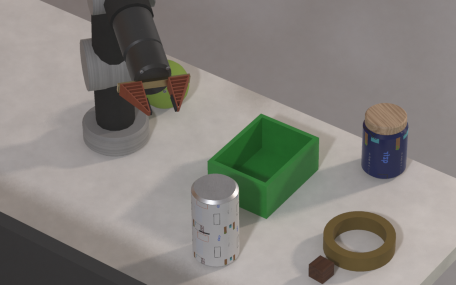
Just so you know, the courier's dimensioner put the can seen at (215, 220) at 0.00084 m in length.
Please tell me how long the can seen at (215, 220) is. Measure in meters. That 0.00084 m doesn't fit this picture. I'd estimate 0.13 m.
